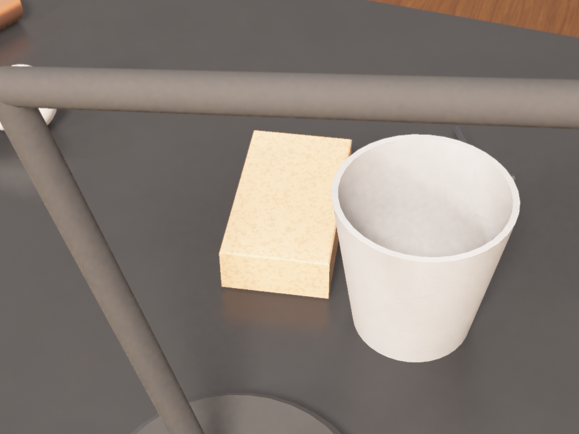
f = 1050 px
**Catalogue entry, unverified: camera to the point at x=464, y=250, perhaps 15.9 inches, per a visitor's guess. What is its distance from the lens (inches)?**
20.7 inches

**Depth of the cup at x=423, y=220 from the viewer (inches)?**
20.9 inches

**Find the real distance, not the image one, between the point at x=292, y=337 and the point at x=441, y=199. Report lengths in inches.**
4 inches

